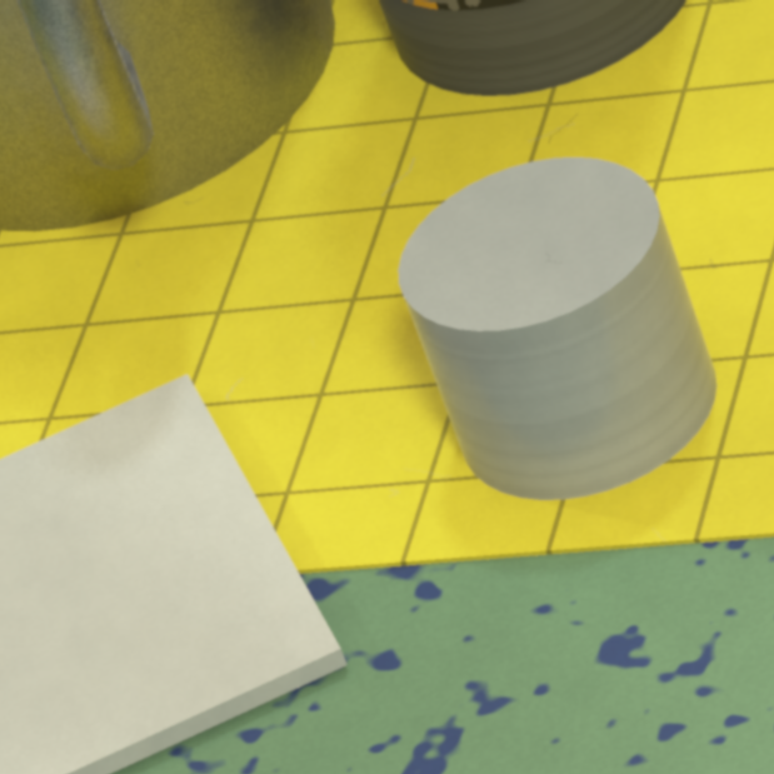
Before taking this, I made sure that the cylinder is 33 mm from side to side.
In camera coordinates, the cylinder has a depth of 771 mm.
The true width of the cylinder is 33 mm.
